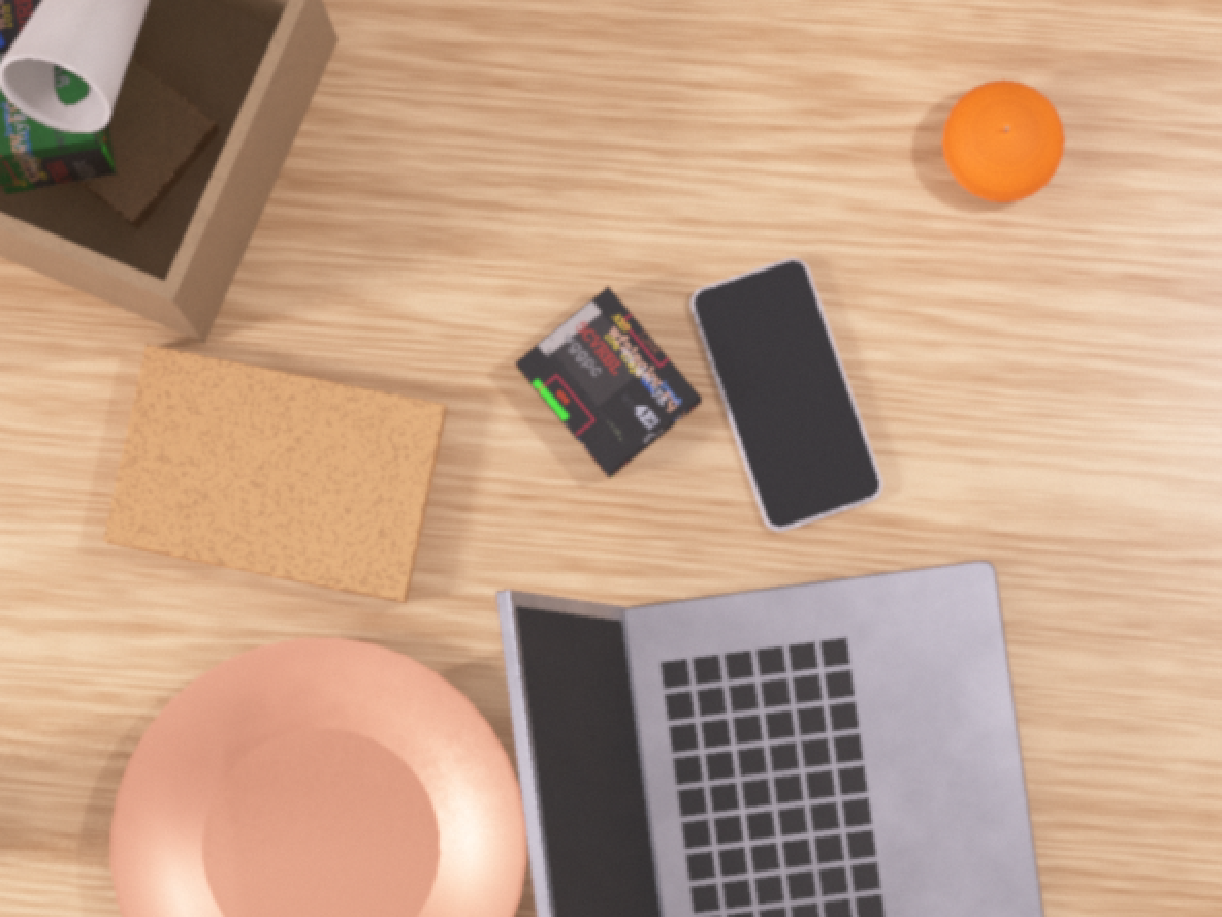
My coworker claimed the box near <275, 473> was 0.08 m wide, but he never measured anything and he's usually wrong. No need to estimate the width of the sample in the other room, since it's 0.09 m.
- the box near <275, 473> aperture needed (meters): 0.12
